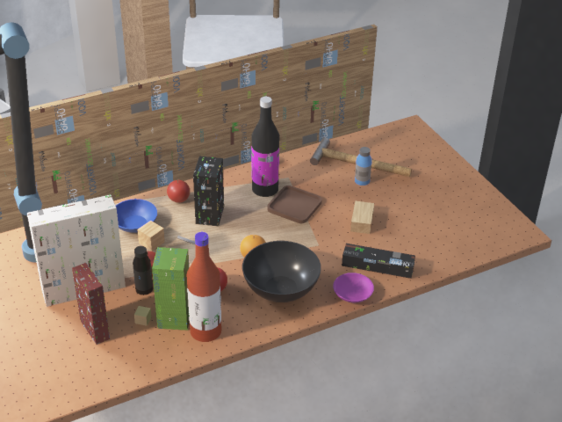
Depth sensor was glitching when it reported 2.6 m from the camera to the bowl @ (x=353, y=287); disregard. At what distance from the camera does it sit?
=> Roughly 2.49 m.
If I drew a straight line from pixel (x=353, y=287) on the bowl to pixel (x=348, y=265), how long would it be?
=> Roughly 0.08 m.
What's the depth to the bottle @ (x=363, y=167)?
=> Roughly 2.78 m.
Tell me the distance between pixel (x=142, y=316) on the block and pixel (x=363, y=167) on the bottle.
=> Roughly 0.8 m.
